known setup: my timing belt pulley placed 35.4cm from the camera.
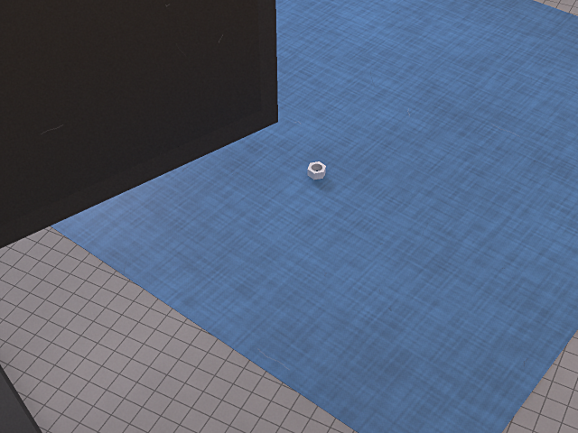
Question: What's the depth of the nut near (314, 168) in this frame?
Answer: 52cm

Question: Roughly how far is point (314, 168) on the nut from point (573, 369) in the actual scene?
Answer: 18.5cm

